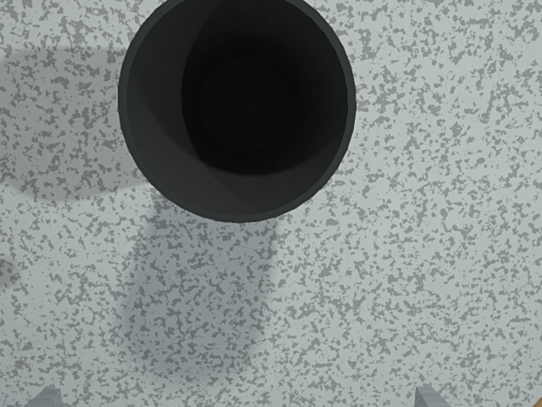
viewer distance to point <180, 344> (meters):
0.279
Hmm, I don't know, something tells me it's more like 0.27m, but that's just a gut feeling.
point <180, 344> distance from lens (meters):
0.279
